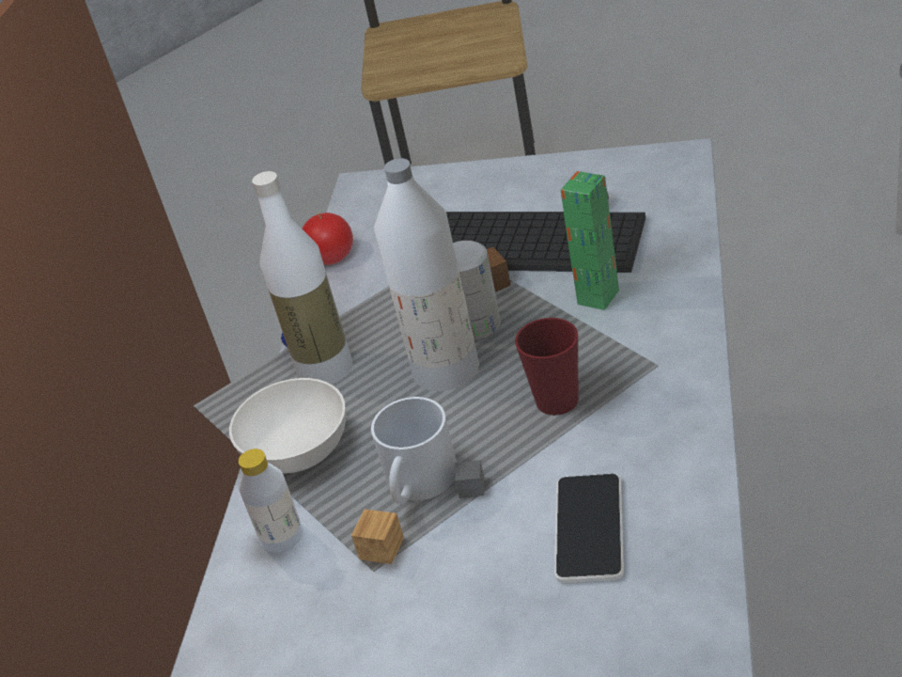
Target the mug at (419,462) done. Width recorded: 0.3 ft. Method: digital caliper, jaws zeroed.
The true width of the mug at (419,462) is 0.3 ft.
